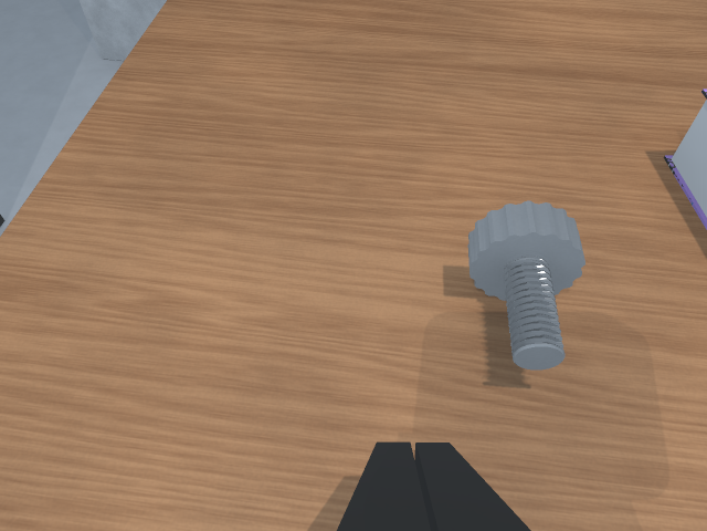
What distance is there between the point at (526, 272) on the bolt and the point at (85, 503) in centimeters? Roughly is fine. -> Approx. 11 centimetres
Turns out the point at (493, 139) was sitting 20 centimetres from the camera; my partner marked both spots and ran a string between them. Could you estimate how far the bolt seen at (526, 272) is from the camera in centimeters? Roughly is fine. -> Approx. 14 centimetres
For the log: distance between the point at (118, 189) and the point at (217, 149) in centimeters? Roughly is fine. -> Approx. 4 centimetres
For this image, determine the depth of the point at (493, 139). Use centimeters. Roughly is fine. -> 20 centimetres
